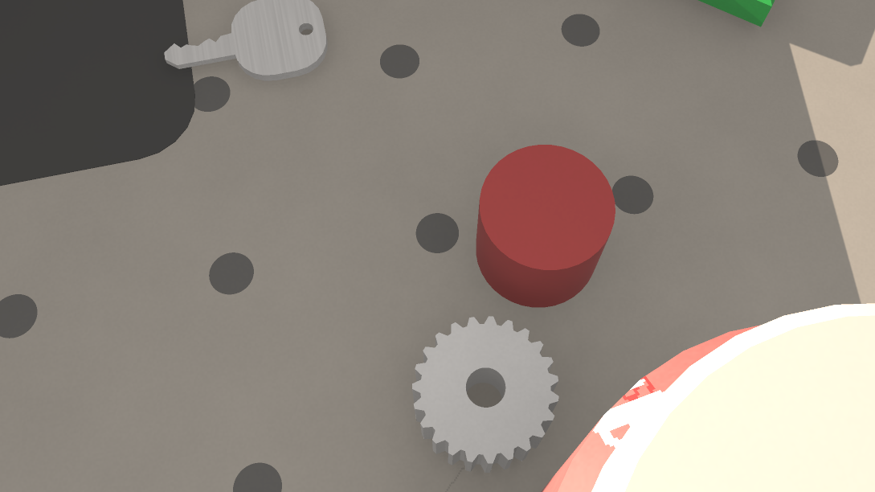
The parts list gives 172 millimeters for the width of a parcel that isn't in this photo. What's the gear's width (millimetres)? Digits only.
31
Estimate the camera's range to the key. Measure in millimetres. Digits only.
259
